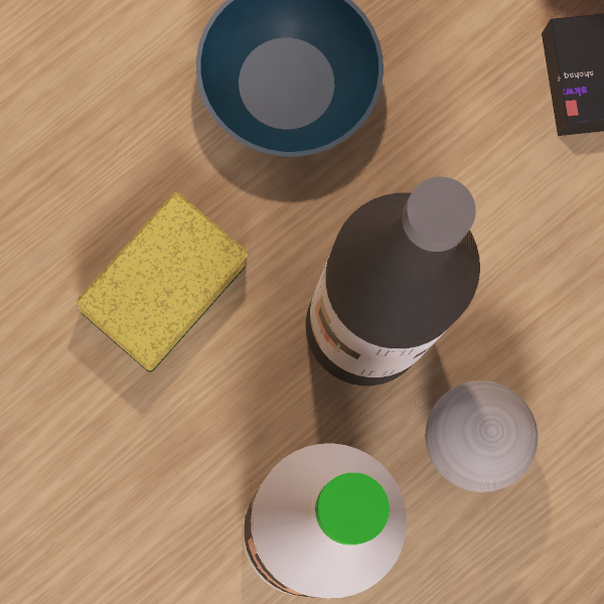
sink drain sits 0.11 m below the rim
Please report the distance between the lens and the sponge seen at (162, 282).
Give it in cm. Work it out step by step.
True size ≈ 6.3 cm
Edge pixels: (124, 247), (201, 315)
Size in the image = √((201 − 124)² + (315 − 247)²) = 103 px
Focal length ≈ 1530 px
Distance = focal length × true size / size in the image = 1530 × 6.3 / 103 = 93.6 cm
